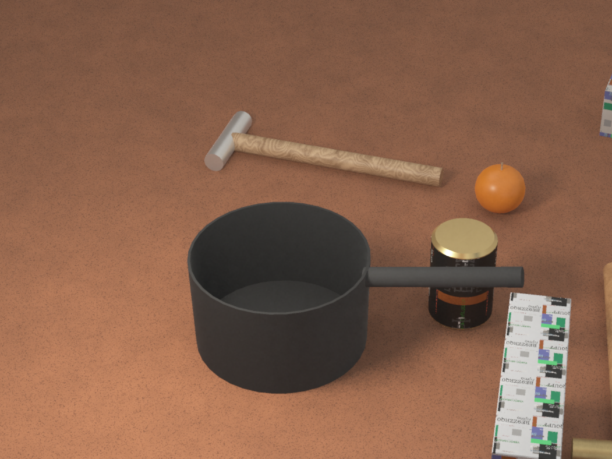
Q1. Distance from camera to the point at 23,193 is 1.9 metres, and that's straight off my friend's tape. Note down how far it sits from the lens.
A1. 1.9 metres

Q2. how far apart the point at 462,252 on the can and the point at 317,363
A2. ~0.2 metres

